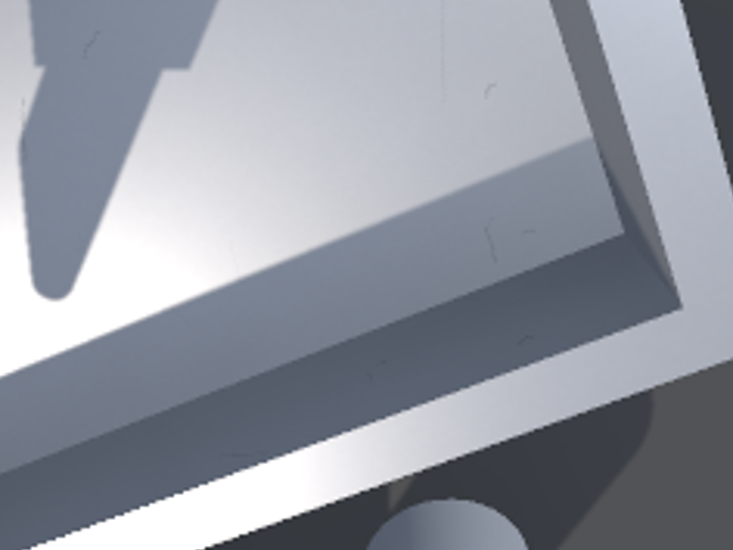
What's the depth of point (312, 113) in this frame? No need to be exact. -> 0.11 meters
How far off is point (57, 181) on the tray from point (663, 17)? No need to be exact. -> 0.06 meters
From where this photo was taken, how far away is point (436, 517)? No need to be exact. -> 0.13 meters
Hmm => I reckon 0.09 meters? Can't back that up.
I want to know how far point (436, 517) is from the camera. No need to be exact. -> 0.13 meters
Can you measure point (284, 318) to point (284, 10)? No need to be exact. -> 0.03 meters
